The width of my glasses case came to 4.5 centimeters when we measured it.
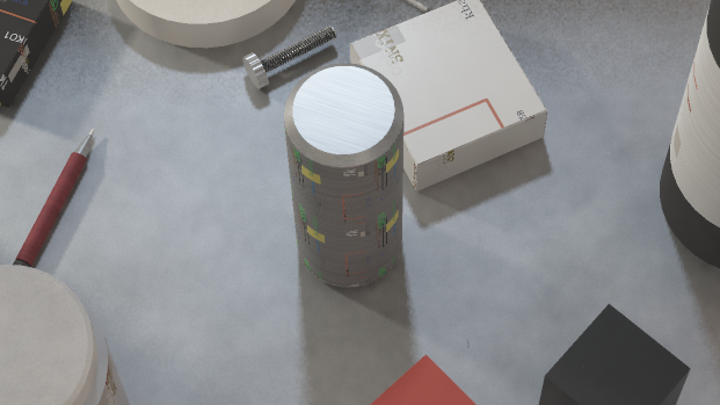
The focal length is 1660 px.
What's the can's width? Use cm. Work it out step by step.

Distance: about 74.7 cm
Edge pixels: (290, 175), (402, 175)
Apparent size = 402 - 290 = 112 px
True size = distance * apparent size / focal length = 74.7 * 112 / 1660 = 5.0 cm
